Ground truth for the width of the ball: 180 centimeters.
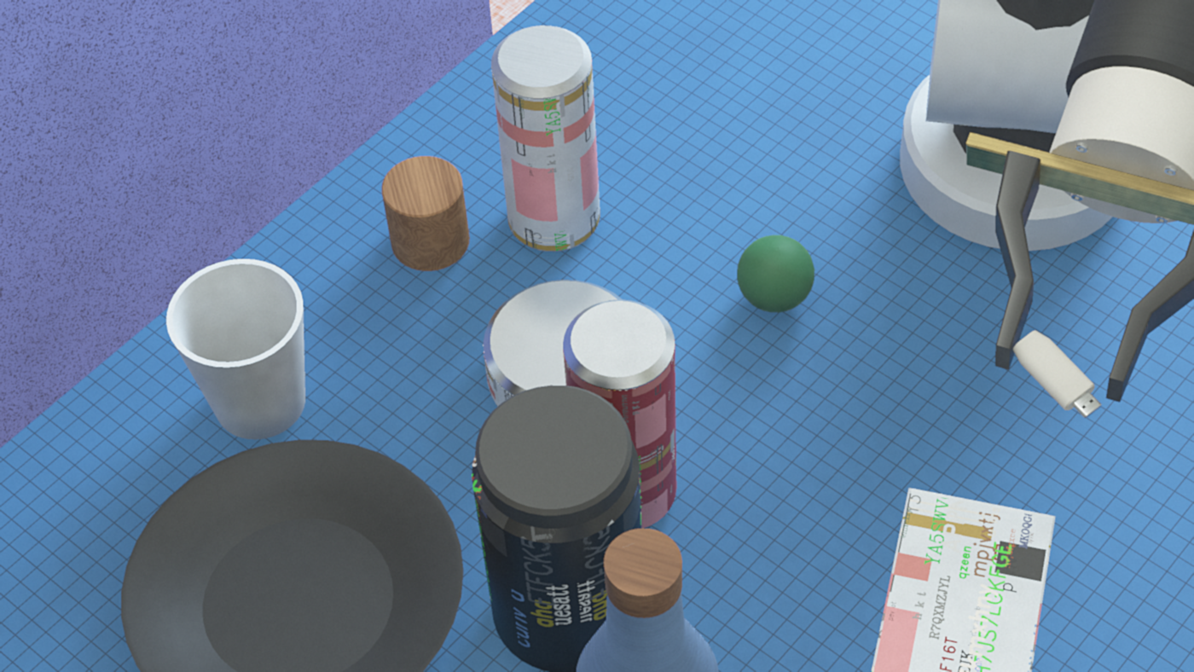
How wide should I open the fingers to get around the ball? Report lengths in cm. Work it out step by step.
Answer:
180 centimeters can't be right, so I'll go by the picture.
Distance from the camera ≈ 114.7 cm
Endpoints: (737, 273), (814, 273)
Apparent size = 814 - 737 = 77 px
Focal length ≈ 2110 px
Real size = distance from the camera · apparent size / focal length = 114.7 · 77 / 2110 = 4.2 cm
